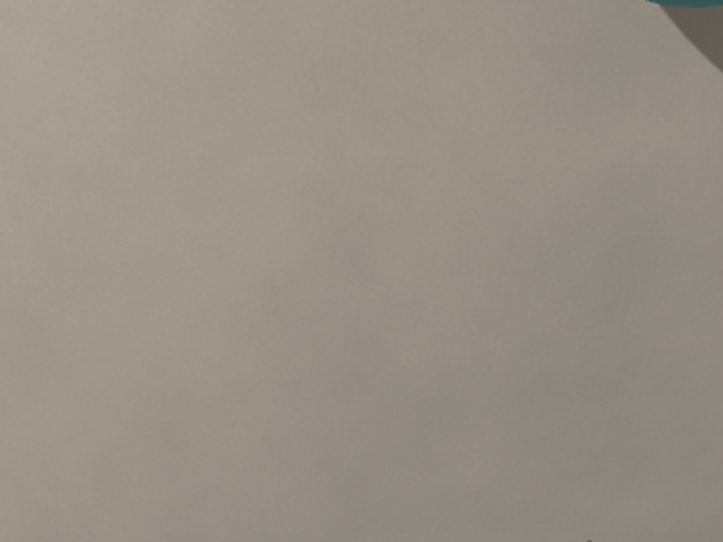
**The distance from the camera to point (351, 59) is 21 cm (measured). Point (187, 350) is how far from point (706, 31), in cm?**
~12.5 cm.

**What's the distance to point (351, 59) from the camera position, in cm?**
21 cm.

